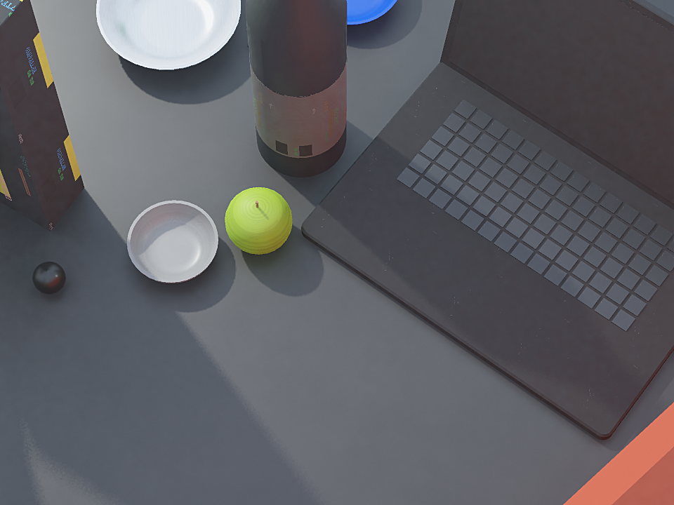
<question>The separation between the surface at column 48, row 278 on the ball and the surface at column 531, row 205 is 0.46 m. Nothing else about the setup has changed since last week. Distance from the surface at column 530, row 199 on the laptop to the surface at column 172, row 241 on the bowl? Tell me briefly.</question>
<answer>Straight line: 0.34 m.</answer>
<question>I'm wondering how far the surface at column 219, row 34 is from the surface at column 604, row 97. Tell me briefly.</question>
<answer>Straight line: 0.39 m.</answer>
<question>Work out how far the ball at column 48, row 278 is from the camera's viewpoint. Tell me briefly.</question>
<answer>1.6 m.</answer>
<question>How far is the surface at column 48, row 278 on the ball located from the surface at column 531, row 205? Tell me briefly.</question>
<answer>It comes to 0.46 m.</answer>
